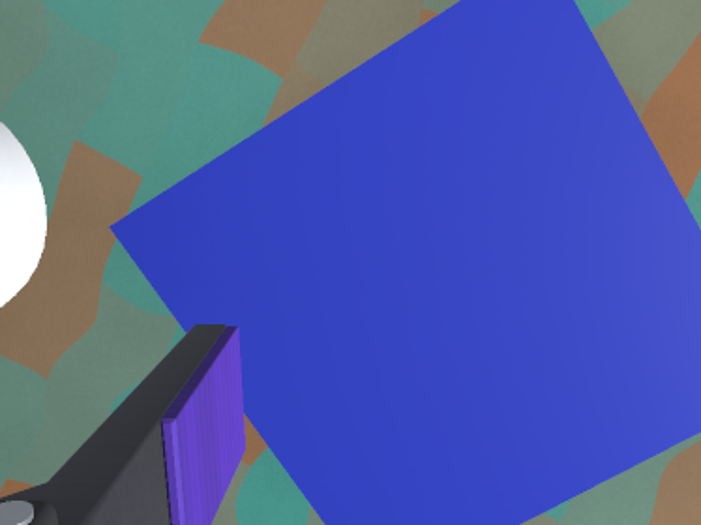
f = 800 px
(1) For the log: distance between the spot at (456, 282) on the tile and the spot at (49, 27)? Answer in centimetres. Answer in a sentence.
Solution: They're about 9.5 centimeters apart.
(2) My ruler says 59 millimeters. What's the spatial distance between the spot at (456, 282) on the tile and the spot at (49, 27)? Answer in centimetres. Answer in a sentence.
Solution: You said it's 5.9 centimeters.
